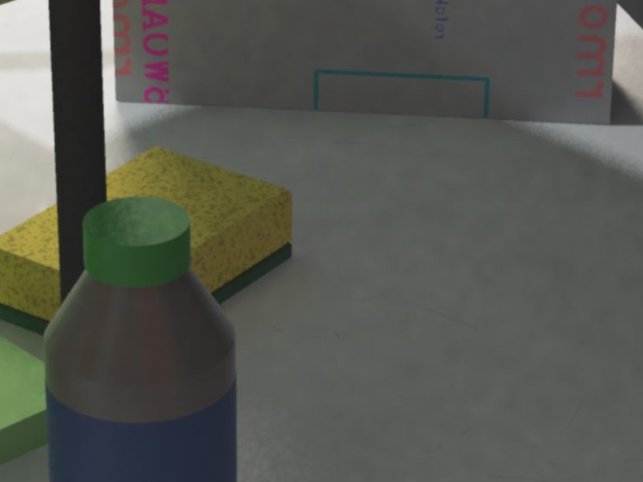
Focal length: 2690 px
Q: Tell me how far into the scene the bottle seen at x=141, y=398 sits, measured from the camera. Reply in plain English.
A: That's 74.5 cm.
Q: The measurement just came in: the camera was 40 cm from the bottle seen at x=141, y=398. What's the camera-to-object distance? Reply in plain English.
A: The stated value is 40 cm.
